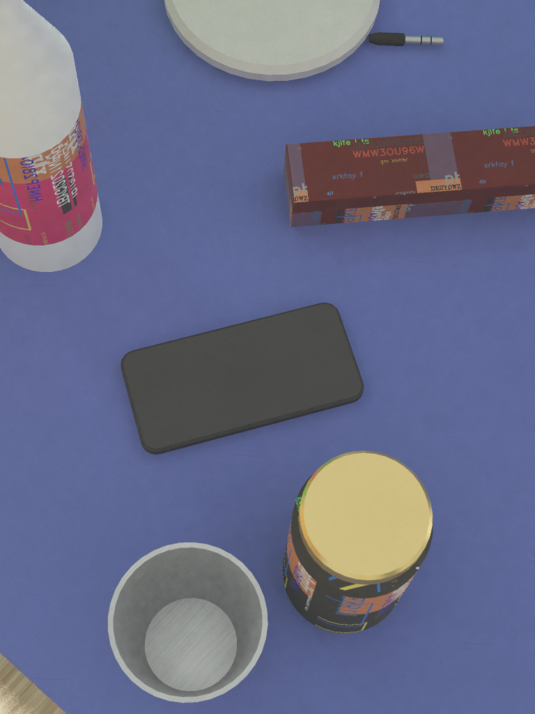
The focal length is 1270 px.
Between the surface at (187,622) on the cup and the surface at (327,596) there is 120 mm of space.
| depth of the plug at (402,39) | 948 mm |
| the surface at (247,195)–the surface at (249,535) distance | 248 mm |
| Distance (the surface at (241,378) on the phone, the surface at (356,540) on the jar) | 205 mm |
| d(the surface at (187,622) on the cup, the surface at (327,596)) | 120 mm |
